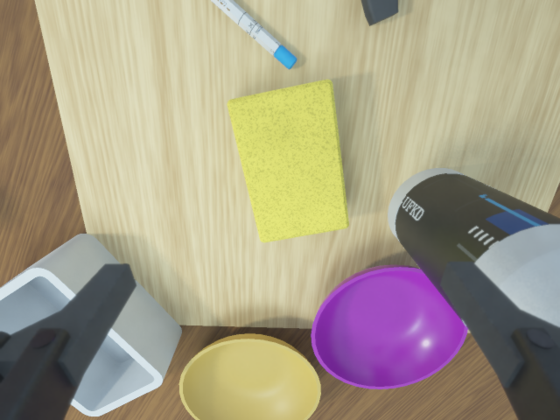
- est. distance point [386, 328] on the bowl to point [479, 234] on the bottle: 161 mm
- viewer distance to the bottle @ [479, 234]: 140 mm
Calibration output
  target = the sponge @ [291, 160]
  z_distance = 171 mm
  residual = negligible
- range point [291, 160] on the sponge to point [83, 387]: 231 mm
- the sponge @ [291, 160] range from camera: 171 mm
